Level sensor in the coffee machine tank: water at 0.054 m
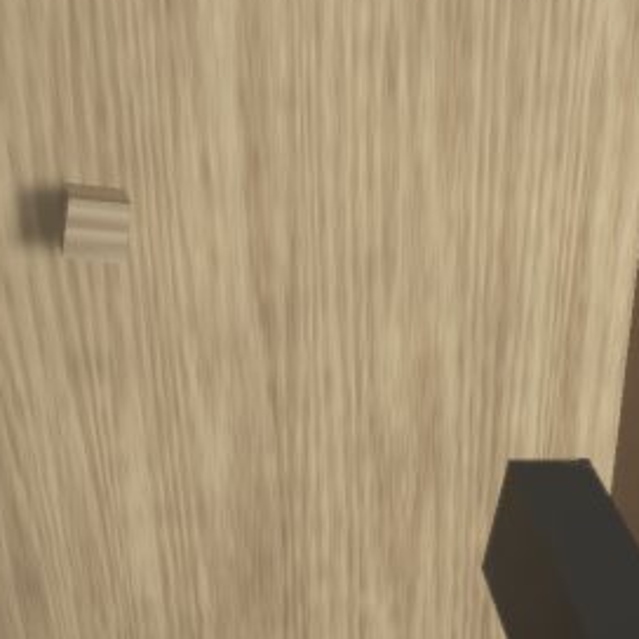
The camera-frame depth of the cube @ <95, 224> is 0.245 m.
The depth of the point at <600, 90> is 0.311 m.
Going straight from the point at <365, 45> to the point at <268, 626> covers 0.248 m.
